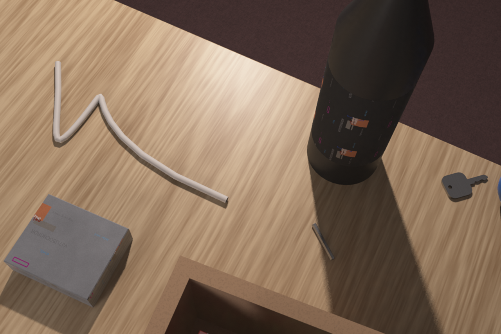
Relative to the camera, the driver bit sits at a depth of 56 cm.
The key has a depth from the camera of 59.5 cm.
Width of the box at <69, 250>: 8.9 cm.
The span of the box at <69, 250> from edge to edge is 8.9 cm.
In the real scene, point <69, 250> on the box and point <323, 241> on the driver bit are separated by 23.3 cm, point to point.
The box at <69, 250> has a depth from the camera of 52.2 cm.
